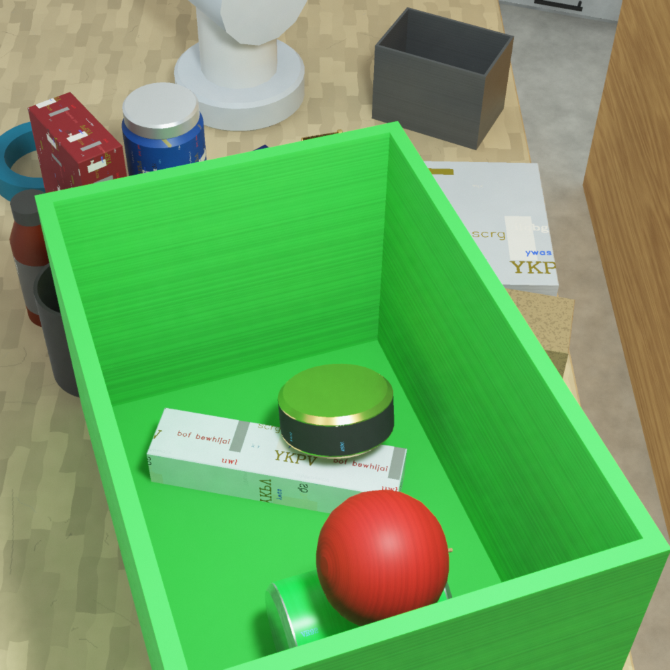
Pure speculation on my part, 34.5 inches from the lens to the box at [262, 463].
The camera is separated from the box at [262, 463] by 33.8 inches.
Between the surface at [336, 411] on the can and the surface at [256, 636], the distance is 6.5 inches.
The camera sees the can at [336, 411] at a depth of 32.9 inches.
